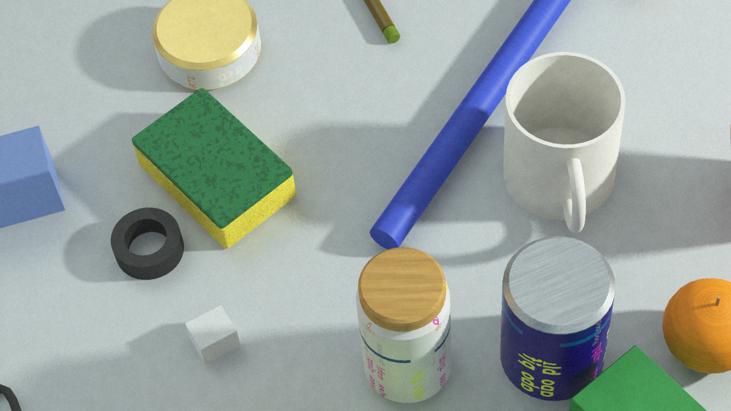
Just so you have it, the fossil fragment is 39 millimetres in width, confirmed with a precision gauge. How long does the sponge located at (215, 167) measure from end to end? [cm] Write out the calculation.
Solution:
Depth ≈ 120.3 cm
Opposite edges: (162, 115), (267, 218)
Size in pixels = √((267 - 162)² + (218 - 115)²) = 147 px
Focal length ≈ 1570 px
Actual size = depth · size in pixels / focal length = 120.3 · 147 / 1570 = 11.3 cm
